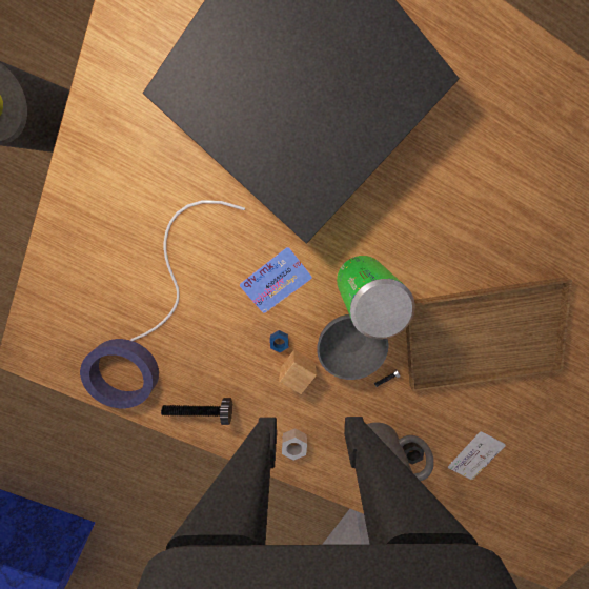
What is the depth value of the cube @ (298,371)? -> 17.9 inches
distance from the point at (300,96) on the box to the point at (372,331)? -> 9.7 inches
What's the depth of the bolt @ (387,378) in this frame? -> 19.4 inches
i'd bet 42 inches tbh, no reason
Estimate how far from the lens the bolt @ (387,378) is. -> 19.4 inches
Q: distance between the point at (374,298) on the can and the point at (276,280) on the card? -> 6.3 inches
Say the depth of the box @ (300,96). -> 12.9 inches
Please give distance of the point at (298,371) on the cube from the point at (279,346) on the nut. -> 1.8 inches
